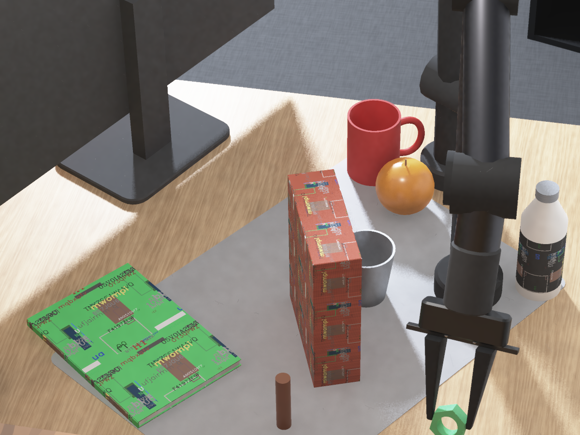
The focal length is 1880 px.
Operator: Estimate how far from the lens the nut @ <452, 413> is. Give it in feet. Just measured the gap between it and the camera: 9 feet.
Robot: 9 feet
